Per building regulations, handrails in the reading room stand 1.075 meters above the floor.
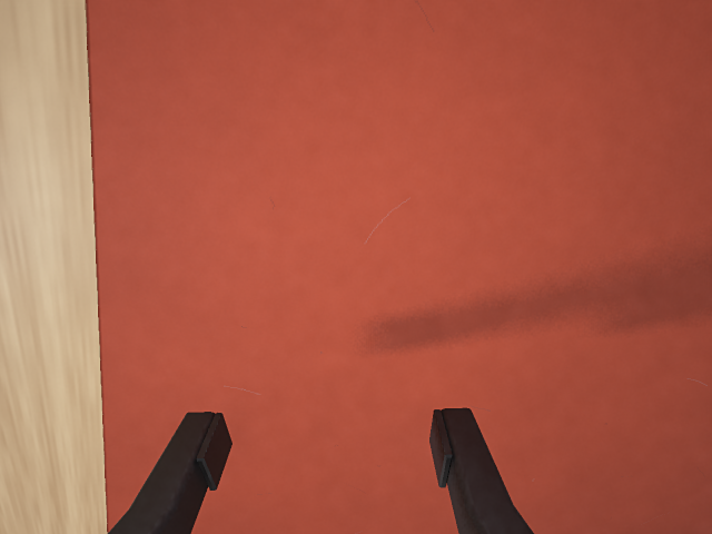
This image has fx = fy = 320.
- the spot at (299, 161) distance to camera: 0.09 meters
